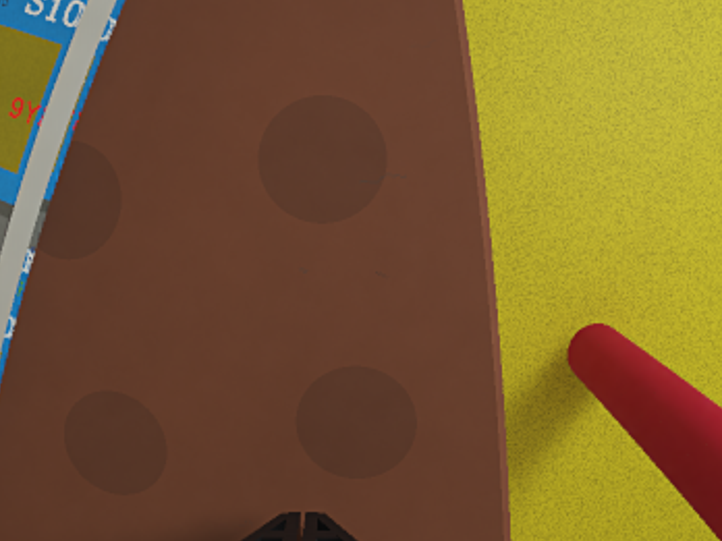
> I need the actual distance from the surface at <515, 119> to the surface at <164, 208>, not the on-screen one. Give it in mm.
roughly 860 mm
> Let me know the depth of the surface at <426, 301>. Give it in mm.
roughly 143 mm
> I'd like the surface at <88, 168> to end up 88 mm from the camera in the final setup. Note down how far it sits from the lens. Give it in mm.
roughly 142 mm
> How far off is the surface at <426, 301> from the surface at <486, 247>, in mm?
roughly 17 mm
